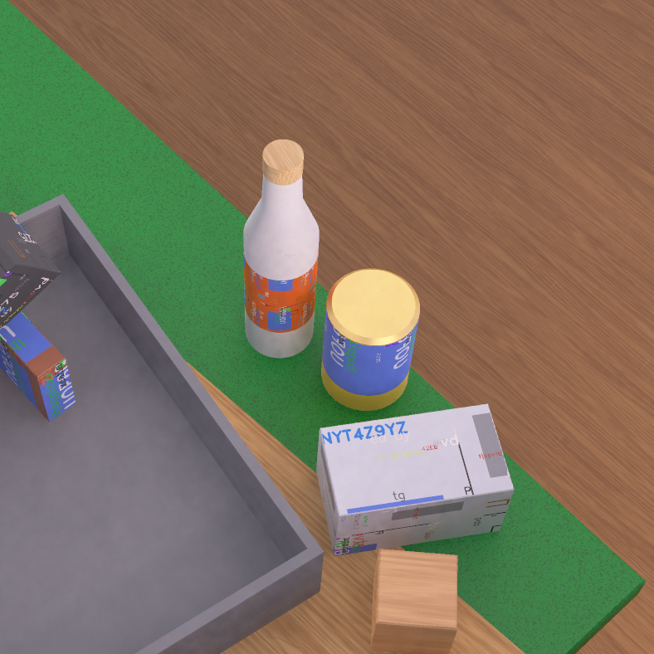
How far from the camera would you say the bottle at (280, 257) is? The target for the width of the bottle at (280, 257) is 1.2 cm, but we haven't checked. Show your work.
Actual size ≈ 5.8 cm
Edges: (244, 248), (318, 248)
Apparent size = 318 − 244 = 74 px
Focal length ≈ 1300 px
Distance = focal length × actual size ÷ apparent size = 1300 × 5.8 ÷ 74 = 101.9 cm
